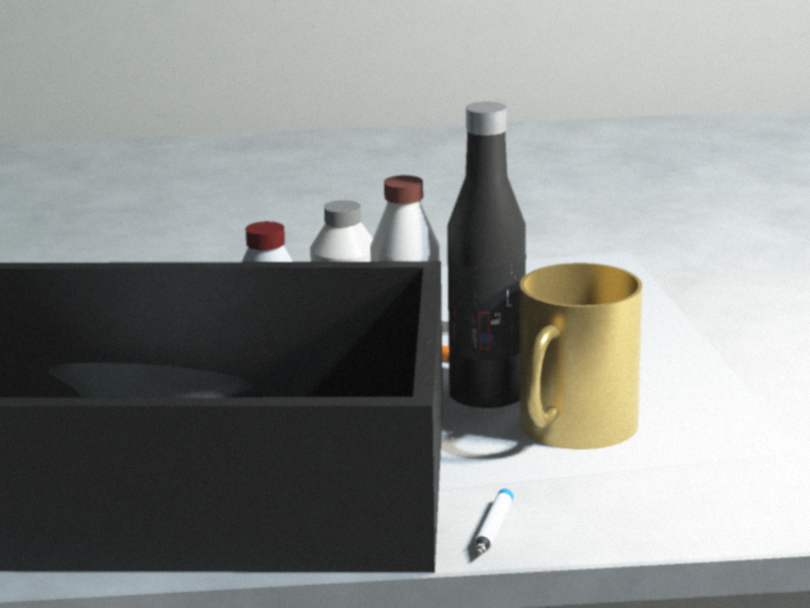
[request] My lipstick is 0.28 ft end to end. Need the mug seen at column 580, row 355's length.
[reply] About 0.5 ft
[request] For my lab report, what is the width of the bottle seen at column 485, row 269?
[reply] About 0.2 ft
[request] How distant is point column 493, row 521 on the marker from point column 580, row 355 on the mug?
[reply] About 0.5 ft
